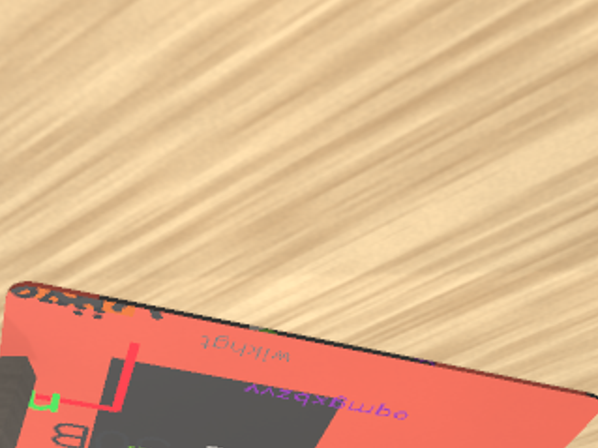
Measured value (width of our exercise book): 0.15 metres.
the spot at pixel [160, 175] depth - 0.11 metres
